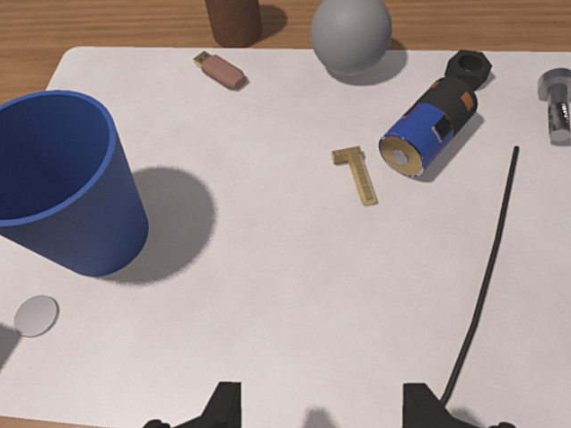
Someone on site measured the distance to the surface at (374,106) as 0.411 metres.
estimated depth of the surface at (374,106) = 0.411 metres
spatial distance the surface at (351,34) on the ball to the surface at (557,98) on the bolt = 0.177 metres
